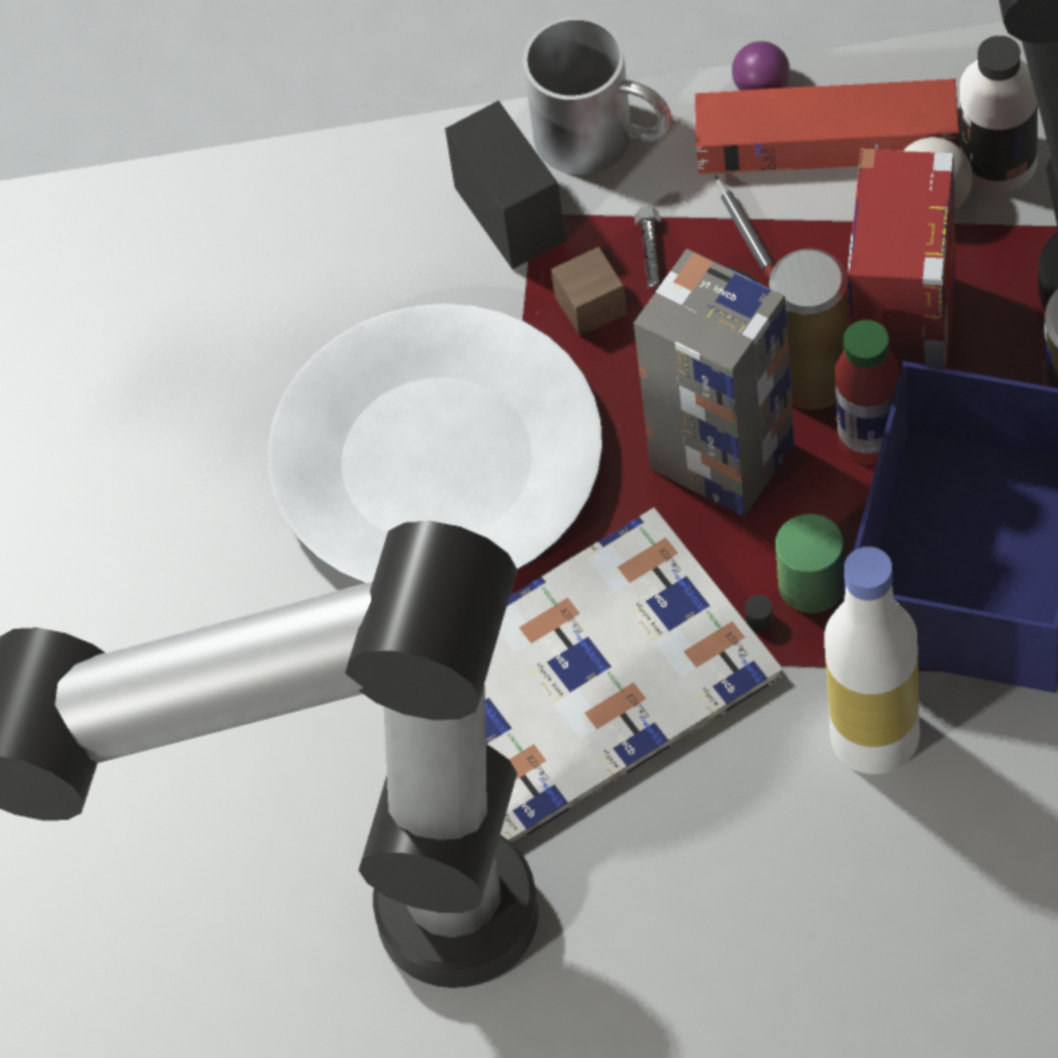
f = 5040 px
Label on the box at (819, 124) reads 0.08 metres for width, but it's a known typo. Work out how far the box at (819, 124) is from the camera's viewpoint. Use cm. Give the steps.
Physical size ≈ 5.8 cm
Edges: (824, 87), (829, 167)
Apparent size = √((829 − 824)² + (167 − 87)²) = 80 px
Depth = focal length × physical size ÷ apparent size = 5040 × 5.8 ÷ 80 = 365.4 cm
